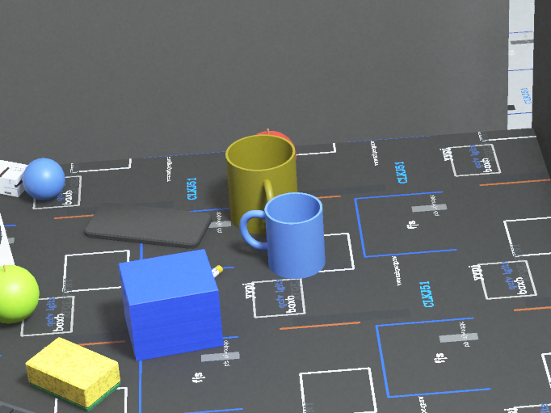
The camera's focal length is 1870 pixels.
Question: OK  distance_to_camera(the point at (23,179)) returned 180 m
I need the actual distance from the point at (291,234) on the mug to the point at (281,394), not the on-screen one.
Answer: ~0.24 m

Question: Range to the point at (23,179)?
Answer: 180 m can't be right. It looks like about 2.51 m.

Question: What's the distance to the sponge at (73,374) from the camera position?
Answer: ~2.14 m

